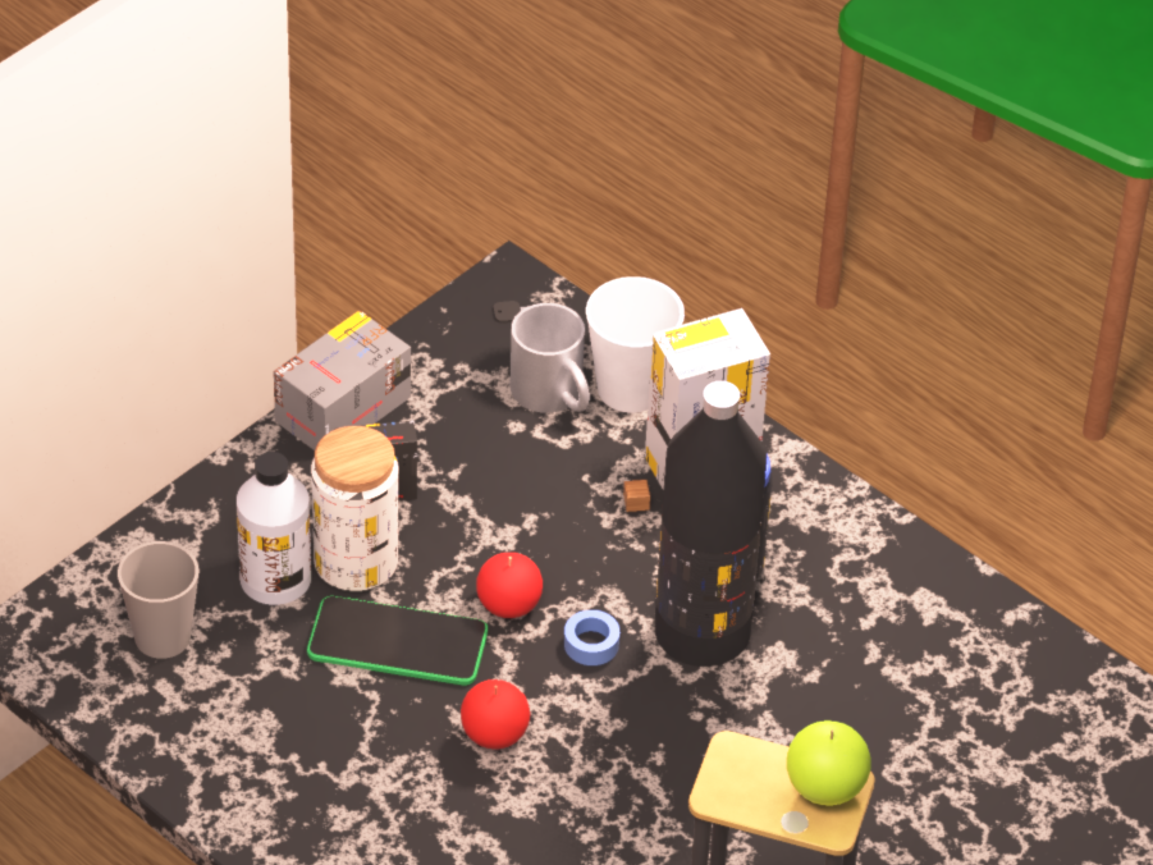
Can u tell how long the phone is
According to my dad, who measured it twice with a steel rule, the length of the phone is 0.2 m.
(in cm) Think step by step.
Physical size = 20.0 cm (from the question)
No estimate is needed, so the answer is 20.0 cm.
